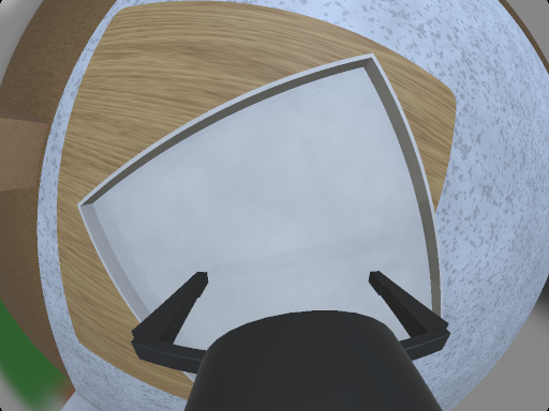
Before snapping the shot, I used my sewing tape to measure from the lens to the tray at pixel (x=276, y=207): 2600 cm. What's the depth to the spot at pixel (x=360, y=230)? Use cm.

13.3 cm

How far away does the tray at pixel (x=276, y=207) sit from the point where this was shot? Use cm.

It looks closer to 13 cm, so I'd double-check that 2600 cm.

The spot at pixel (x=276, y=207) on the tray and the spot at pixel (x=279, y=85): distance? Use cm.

7.2 cm

